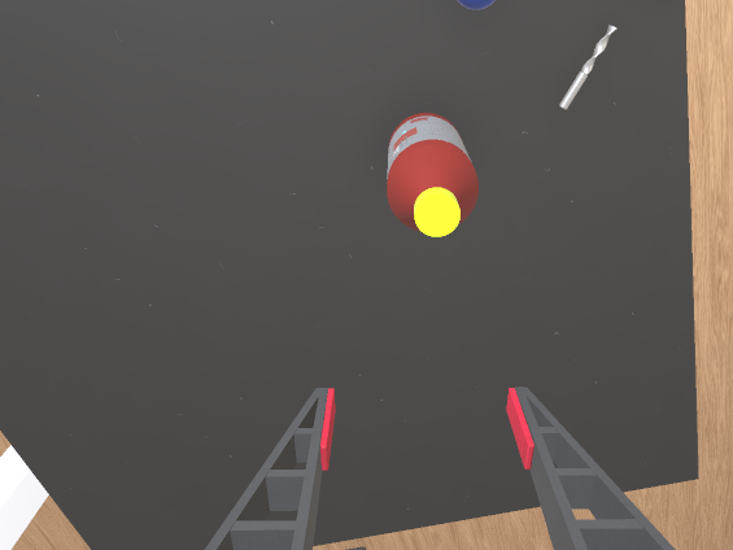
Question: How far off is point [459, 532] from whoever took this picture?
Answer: 1.746 m

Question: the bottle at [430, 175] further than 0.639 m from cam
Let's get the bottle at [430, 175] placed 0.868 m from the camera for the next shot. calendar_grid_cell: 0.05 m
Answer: no

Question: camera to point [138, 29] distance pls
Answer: 0.483 m

